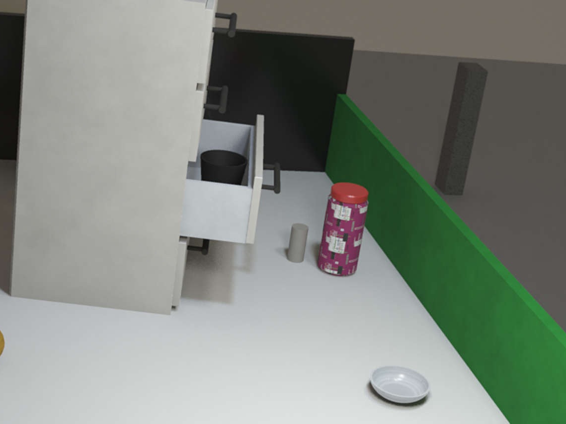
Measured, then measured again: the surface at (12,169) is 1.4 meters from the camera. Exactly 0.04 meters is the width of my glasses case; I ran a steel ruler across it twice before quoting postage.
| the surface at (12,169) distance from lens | 1.4 meters |
